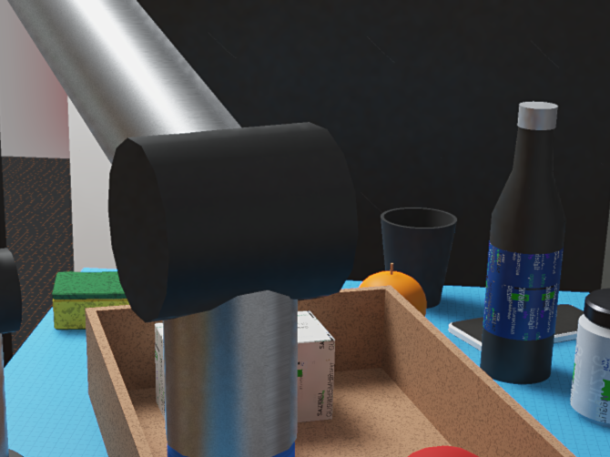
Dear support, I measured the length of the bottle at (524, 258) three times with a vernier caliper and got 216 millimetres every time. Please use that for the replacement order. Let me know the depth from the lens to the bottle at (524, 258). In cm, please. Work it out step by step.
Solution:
Actual size = 21.6 cm (given)
Edges: (513, 383), (539, 102)
Size in pixels = √((539 − 513)² + (383 − 102)²) = 282 px
Focal length ≈ 1260 px
Depth = focal length × actual size / size in pixels = 1260 × 21.6 / 282 = 96.5 cm
